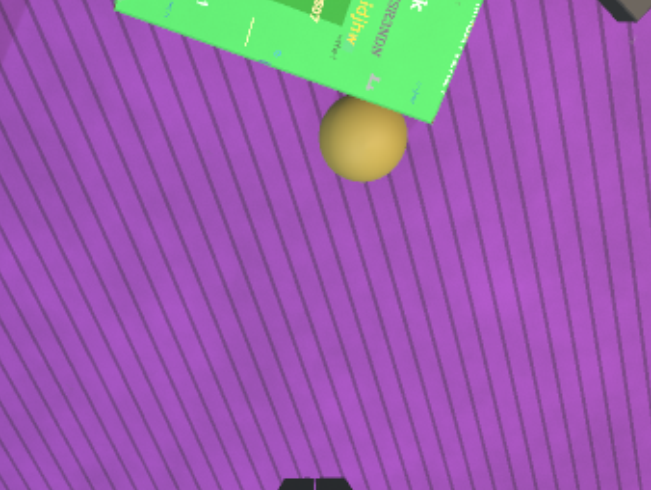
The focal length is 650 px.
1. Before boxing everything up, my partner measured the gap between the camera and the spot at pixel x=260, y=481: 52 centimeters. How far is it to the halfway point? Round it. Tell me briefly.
Going by the figure you gave, it's 26 centimeters.
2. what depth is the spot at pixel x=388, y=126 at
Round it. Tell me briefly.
The depth is 38 centimeters.
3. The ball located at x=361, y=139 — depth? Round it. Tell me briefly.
38 centimeters from the camera.
